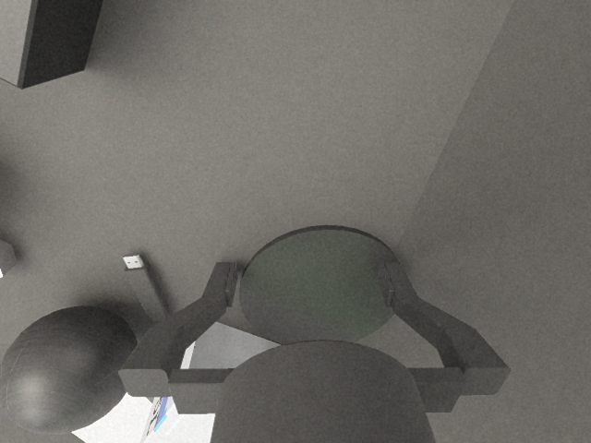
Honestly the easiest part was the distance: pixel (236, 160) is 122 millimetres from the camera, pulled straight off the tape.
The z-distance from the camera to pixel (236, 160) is 122 millimetres.
